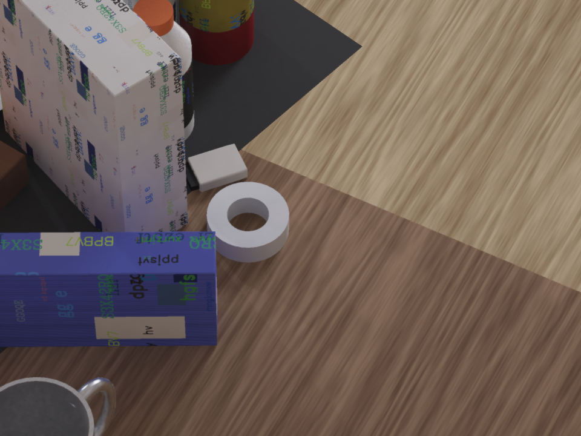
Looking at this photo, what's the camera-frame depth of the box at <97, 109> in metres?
The depth is 1.66 meters.

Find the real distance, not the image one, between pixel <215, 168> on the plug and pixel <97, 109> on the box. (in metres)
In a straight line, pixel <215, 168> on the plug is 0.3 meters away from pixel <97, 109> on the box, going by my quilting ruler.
0.3 meters, going by the figure you gave.

